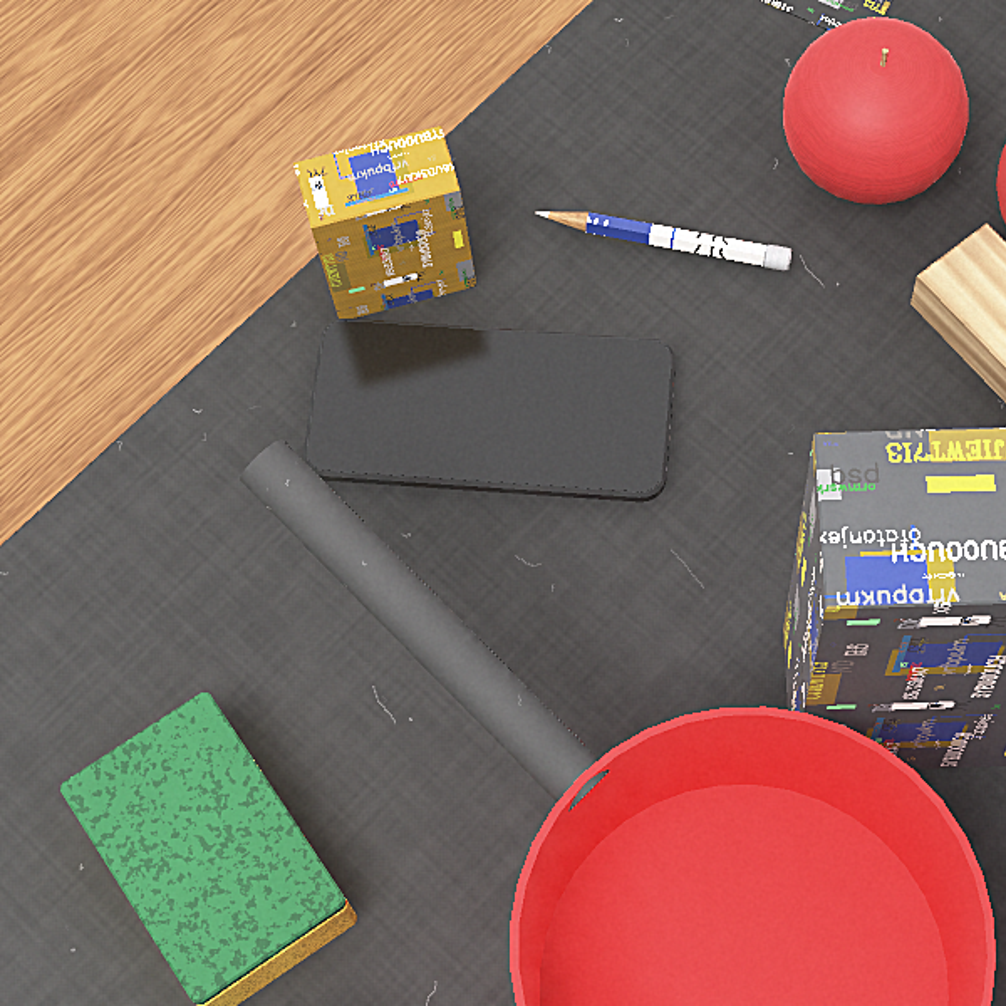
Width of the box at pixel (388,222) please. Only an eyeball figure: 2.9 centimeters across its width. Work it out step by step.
Depth ≈ 89.8 cm
Edges: (316, 242), (462, 204)
Size in the image = √((462 - 316)² + (242 - 204)²) = 151 px
Focal length ≈ 2200 px
Actual size = depth × size in the image / focal length = 89.8 × 151 / 2200 = 6.2 cm
